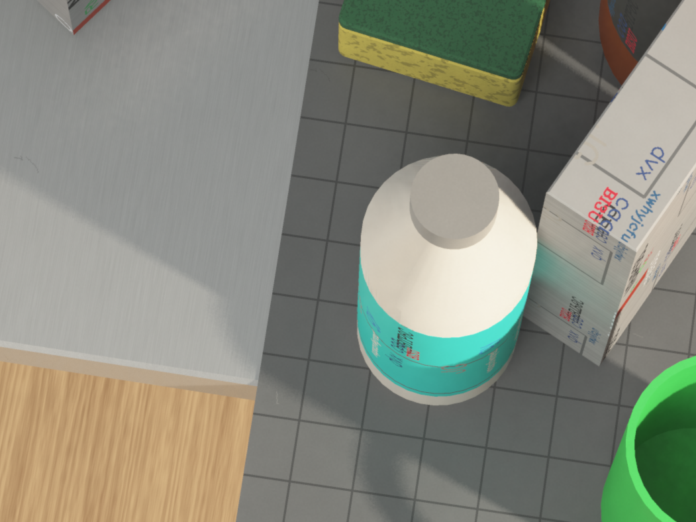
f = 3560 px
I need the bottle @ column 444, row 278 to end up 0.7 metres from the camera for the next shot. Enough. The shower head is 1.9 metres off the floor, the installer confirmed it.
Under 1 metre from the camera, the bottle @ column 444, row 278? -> no
